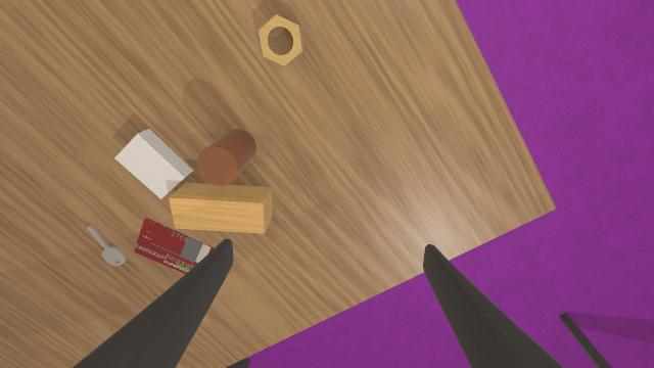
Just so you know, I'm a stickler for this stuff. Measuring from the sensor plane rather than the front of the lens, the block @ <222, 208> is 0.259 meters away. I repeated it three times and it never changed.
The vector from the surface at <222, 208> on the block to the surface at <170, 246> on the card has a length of 0.105 meters.
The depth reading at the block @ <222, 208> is 0.259 meters.
